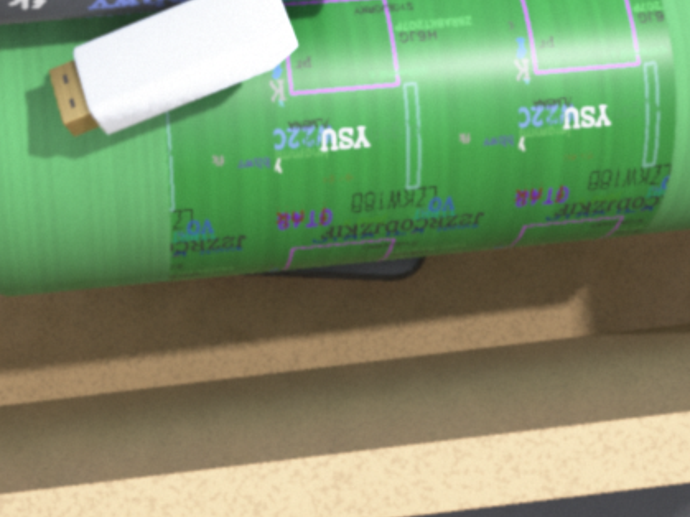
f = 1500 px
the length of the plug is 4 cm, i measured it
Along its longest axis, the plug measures 4 cm.
